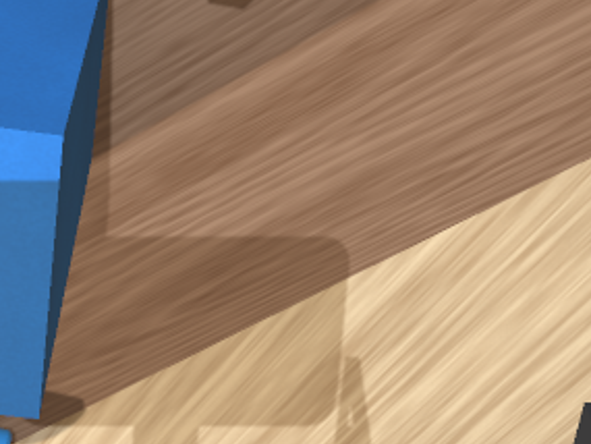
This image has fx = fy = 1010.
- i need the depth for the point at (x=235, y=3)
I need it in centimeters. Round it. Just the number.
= 20
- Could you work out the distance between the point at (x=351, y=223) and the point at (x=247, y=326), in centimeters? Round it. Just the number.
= 4
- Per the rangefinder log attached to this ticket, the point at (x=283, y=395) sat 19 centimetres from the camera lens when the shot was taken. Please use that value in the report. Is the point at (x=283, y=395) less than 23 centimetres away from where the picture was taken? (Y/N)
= Y
